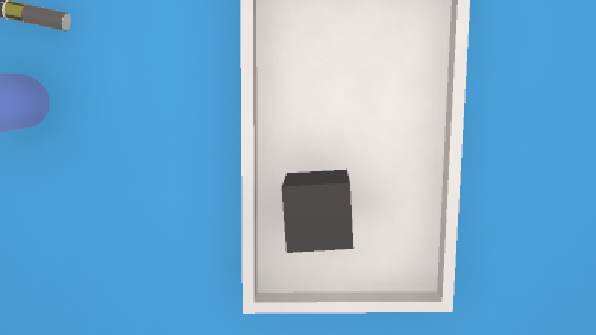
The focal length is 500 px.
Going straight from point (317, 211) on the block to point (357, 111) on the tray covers 6.7 cm.
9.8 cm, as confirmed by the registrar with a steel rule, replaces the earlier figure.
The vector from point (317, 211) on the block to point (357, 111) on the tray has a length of 9.8 cm.
